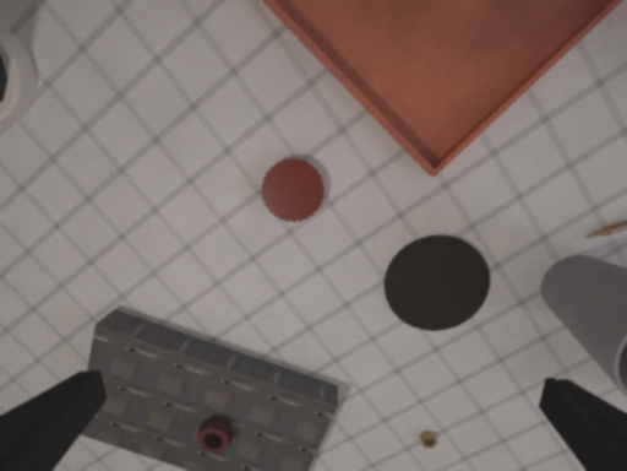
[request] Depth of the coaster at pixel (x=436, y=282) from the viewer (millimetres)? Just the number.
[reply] 343
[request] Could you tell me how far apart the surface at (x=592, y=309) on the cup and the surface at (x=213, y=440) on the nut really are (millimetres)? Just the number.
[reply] 371
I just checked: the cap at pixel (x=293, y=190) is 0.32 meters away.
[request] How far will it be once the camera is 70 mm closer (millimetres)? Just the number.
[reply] 250
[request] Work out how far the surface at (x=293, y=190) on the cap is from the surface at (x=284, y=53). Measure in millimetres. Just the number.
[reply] 117
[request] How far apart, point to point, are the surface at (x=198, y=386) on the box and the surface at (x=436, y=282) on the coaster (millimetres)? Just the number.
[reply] 266
